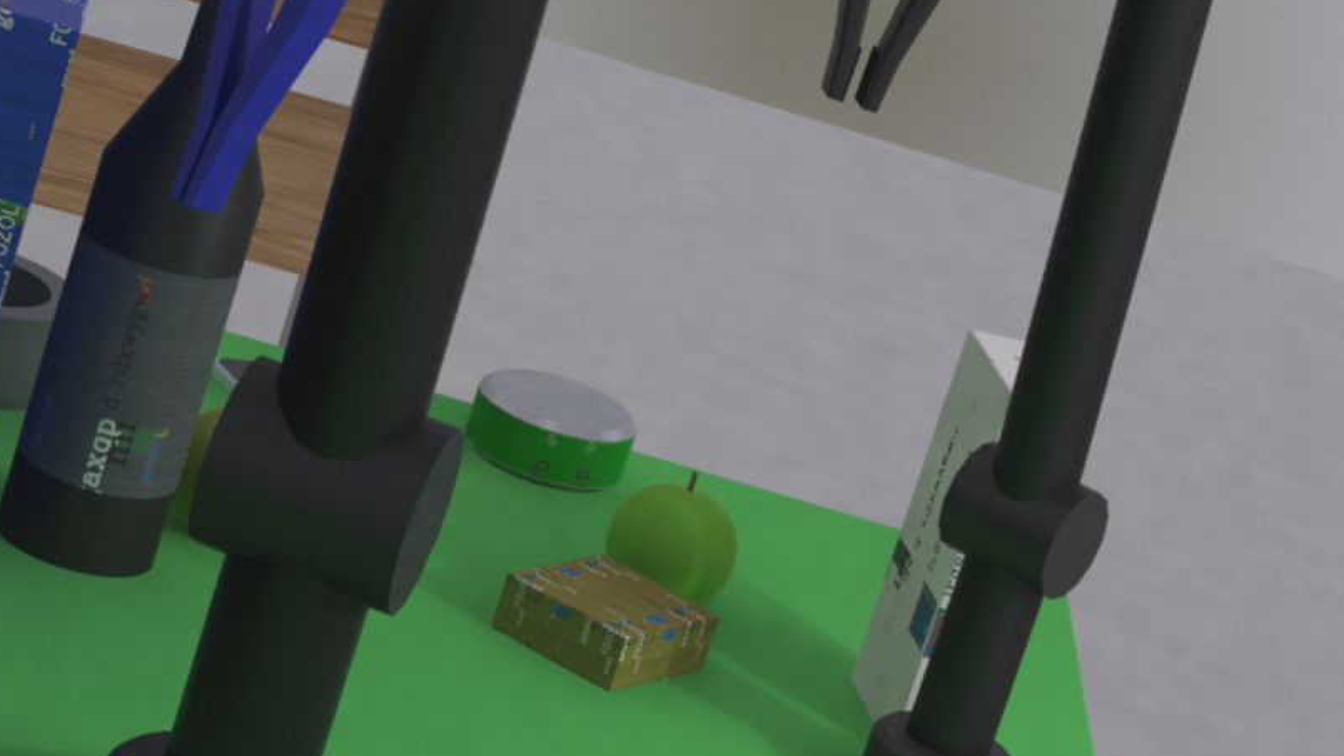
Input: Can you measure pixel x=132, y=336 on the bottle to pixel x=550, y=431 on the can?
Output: around 0.38 metres
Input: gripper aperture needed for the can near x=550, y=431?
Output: around 0.08 metres
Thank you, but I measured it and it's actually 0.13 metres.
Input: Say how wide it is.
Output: 0.13 metres
